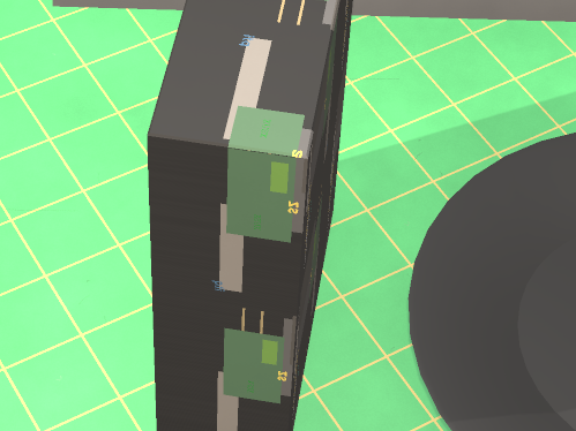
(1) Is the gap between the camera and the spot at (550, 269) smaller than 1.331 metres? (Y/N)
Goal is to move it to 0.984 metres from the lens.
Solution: Y
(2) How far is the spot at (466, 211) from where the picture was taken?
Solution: 0.84 metres
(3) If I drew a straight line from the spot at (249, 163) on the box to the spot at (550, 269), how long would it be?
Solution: 0.275 metres
